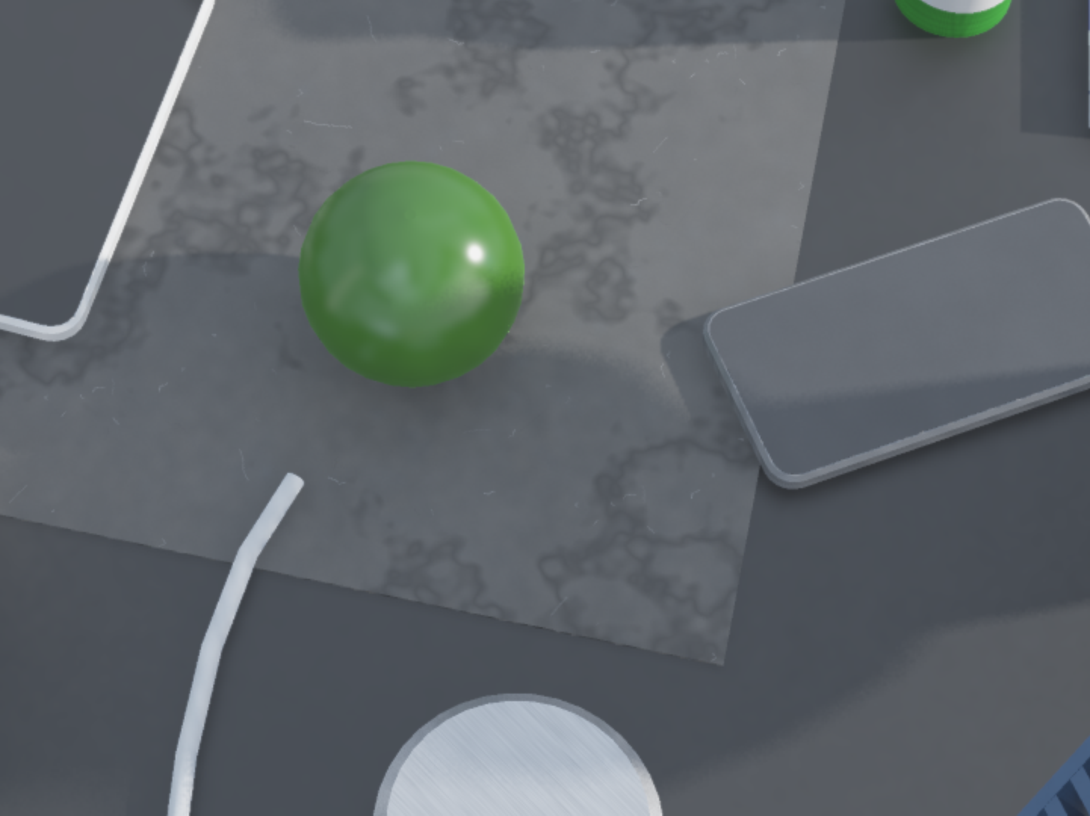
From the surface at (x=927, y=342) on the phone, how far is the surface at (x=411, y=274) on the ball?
0.181 meters.

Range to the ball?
0.829 meters.

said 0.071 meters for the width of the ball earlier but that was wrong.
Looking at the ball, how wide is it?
0.072 meters.

